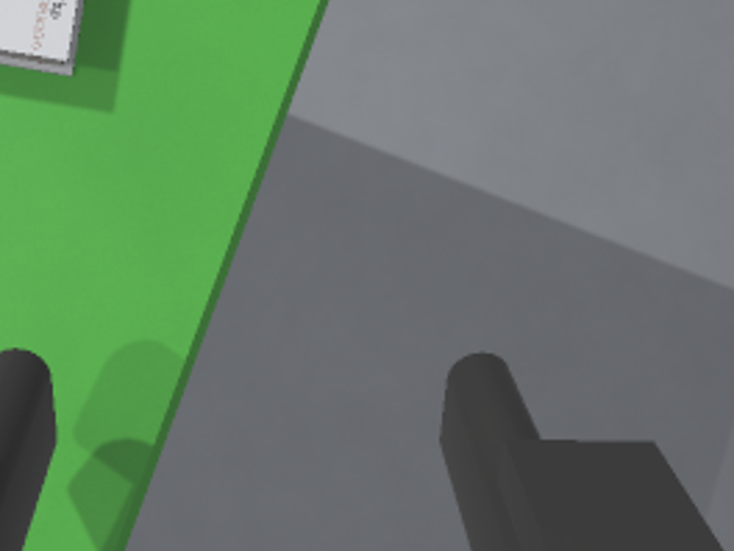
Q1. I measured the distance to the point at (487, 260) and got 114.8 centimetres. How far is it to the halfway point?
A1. 57.4 centimetres

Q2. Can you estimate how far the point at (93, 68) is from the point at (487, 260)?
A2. Approximately 93.7 centimetres

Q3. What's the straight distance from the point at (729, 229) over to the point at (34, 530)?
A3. Approximately 114.3 centimetres

